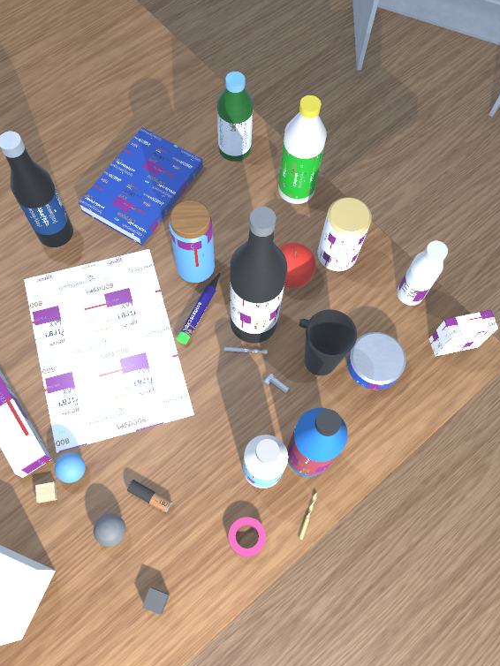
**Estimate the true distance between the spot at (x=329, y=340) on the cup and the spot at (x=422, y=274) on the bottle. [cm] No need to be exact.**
Around 17 centimeters, point to point.

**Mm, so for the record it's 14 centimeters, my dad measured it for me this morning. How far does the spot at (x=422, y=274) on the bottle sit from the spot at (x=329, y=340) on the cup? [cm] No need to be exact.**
I get 14 centimeters.

